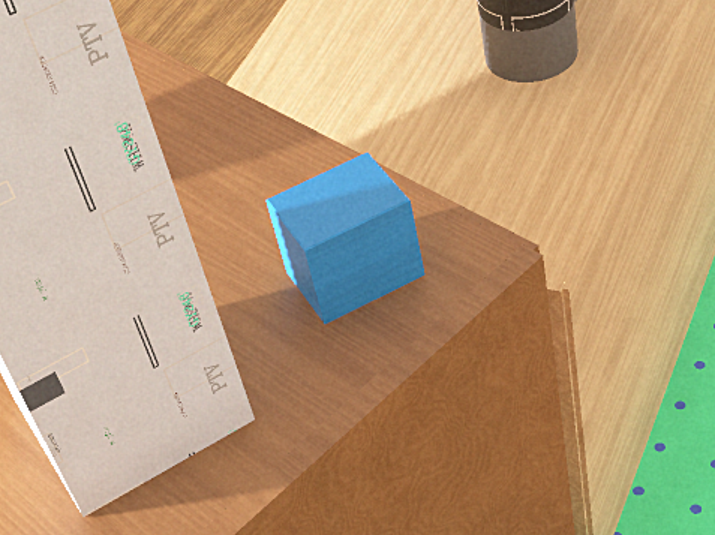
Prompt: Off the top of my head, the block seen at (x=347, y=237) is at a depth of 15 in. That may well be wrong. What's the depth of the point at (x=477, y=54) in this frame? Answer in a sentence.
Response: Relative to the camera, the point at (x=477, y=54) sits at a depth of 38 in.

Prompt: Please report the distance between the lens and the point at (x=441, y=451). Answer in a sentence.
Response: The camera sees the point at (x=441, y=451) at a depth of 22.7 in.

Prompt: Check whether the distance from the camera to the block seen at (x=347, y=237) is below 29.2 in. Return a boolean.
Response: true

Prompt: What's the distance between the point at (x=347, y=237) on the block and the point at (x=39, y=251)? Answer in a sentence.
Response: Taking depth into account, the point at (x=347, y=237) on the block and the point at (x=39, y=251) are 5.3 in apart.

